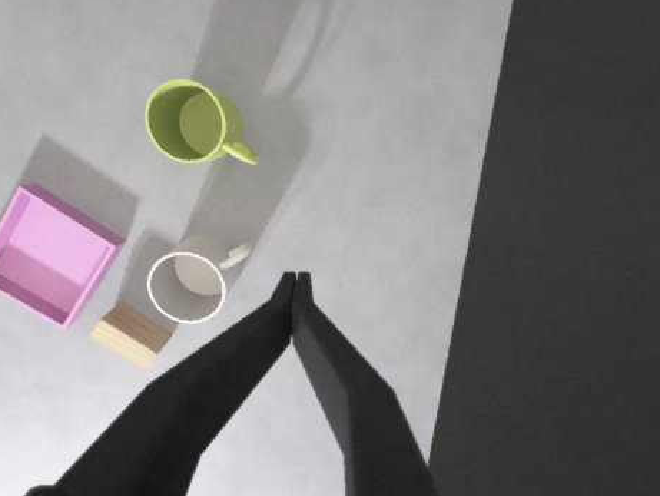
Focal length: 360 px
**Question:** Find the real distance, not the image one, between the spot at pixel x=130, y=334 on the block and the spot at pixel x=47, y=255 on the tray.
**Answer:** 16 cm

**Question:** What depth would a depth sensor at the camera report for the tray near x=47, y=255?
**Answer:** 48.5 cm

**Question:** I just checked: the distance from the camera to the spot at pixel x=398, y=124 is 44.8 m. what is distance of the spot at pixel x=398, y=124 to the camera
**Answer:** 44.8 m can't be right. It looks like about 44.8 cm.

